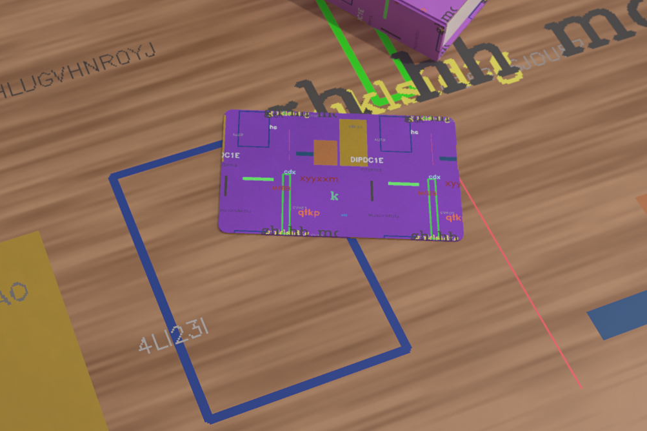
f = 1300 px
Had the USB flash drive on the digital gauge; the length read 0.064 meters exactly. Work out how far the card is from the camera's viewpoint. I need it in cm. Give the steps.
True size ≈ 8.6 cm
Edges: (221, 171), (459, 179)
Size in pixels = √((459 - 221)² + (179 - 171)²) = 238 px
Depth = focal length · true size / size in pixels = 1300 · 8.6 / 238 = 47.0 cm
